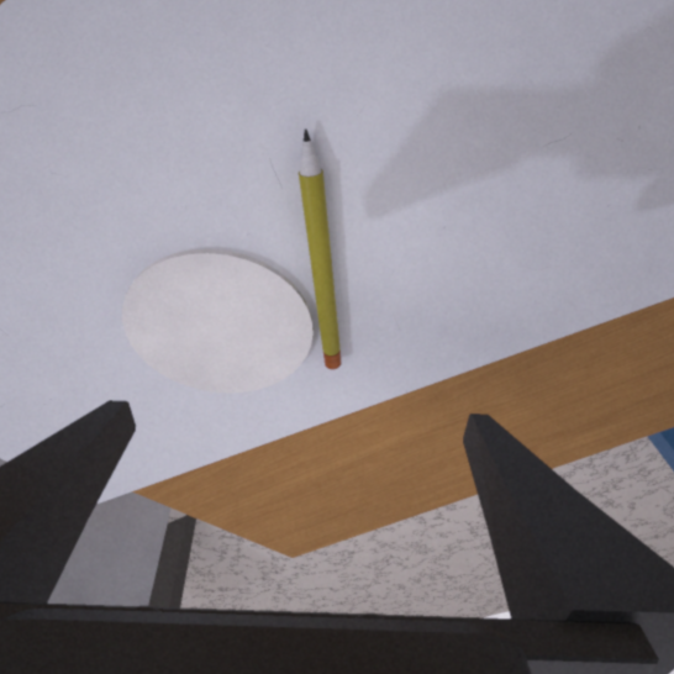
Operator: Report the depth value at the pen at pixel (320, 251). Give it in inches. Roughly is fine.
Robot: 7 inches
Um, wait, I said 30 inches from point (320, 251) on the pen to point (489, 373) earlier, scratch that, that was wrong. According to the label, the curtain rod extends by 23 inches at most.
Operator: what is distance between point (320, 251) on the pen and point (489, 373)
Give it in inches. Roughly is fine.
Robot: 6 inches
